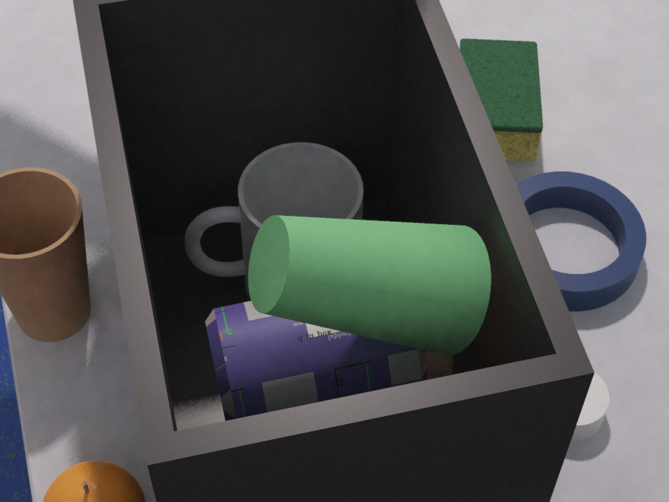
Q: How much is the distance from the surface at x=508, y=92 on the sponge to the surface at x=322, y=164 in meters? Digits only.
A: 0.183
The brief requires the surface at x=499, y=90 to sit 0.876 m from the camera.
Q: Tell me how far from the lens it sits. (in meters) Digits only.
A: 0.9
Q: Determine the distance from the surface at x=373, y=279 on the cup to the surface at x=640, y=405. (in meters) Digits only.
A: 0.282
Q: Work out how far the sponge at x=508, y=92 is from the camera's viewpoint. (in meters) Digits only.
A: 0.899
